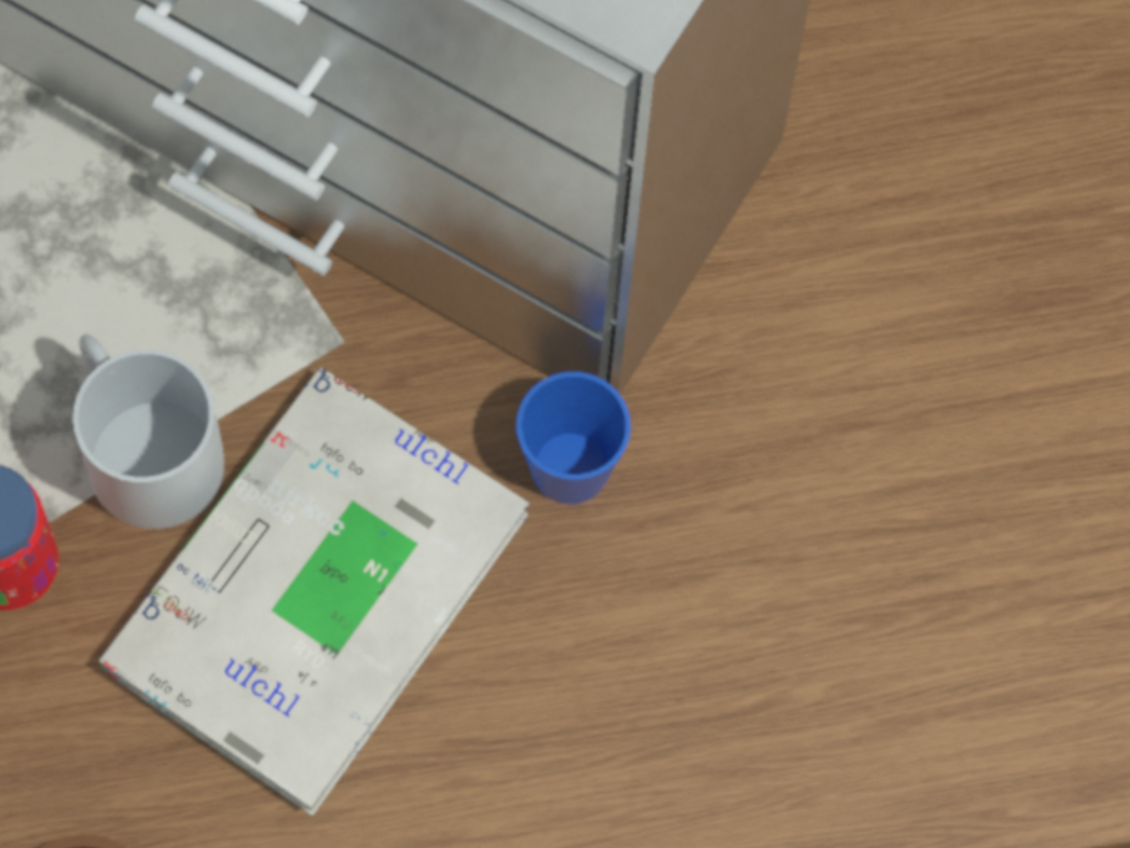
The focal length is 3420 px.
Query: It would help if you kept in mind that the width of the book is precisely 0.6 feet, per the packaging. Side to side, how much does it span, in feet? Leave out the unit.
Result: 0.6
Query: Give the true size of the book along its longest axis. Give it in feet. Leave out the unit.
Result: 0.9
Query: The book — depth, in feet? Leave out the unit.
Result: 7.8
